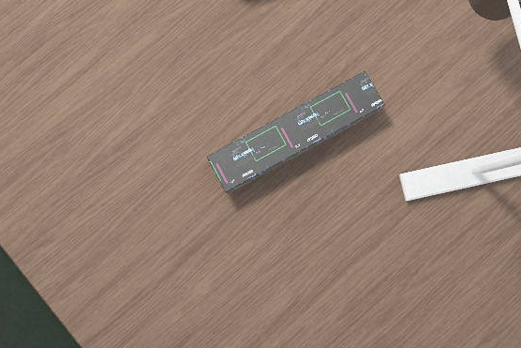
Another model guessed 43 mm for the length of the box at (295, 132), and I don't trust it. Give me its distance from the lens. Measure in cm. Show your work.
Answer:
Actual span ≈ 19.2 cm
Edge pixels: (216, 175), (375, 89)
Span in the image = √((375 − 216)² + (175 − 89)²) = 181 px
Focal length ≈ 660 px
Distance from the camera = focal length × actual span ÷ span in the image = 660 × 19.2 ÷ 181 = 70.0 cm
